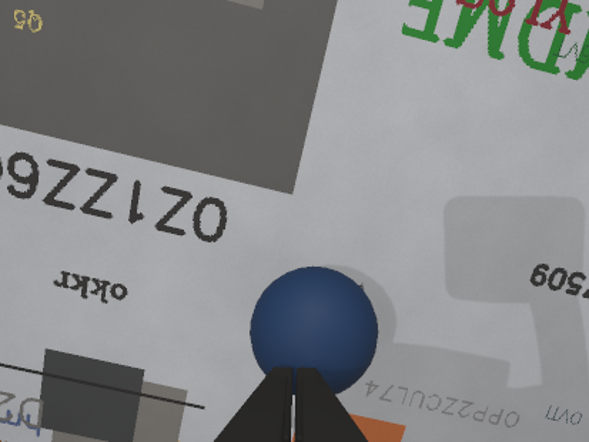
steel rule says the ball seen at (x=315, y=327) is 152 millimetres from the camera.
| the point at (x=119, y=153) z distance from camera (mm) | 200 |
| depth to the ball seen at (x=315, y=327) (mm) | 152 |
